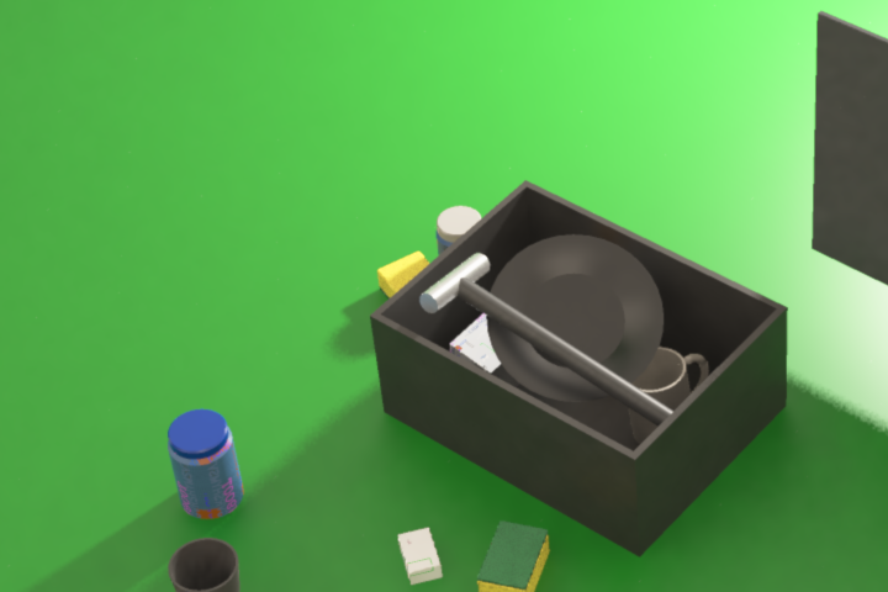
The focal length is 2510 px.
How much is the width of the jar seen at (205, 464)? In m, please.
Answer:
The width across the jar seen at (205, 464) works out to 0.07 m.
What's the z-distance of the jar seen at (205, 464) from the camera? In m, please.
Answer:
The depth of the jar seen at (205, 464) is 2.96 m.
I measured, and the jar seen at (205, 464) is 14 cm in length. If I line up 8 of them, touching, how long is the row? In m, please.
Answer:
That comes to 1.12 m.
